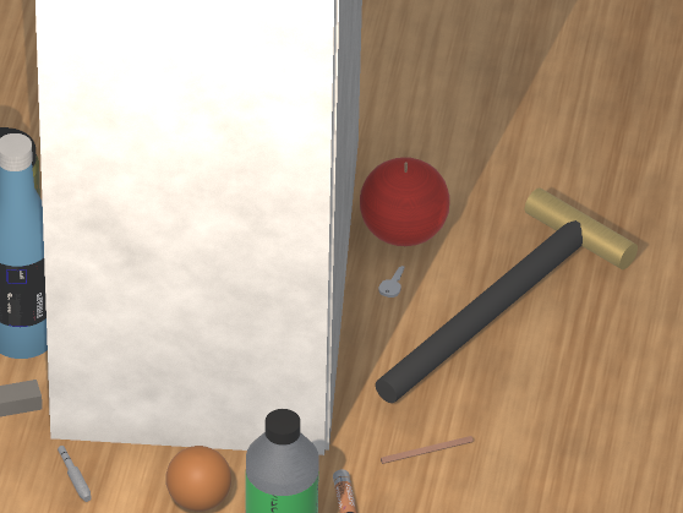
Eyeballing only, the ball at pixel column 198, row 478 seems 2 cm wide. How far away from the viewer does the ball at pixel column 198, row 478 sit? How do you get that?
Actual size ≈ 5.4 cm
Endpoints: (167, 478), (230, 478)
Size in pixels = 230 - 167 = 63 px
Focal length ≈ 5100 px
Distance from the camera = focal length · actual size / size in pixels = 5100 · 5.4 / 63 = 437.1 cm
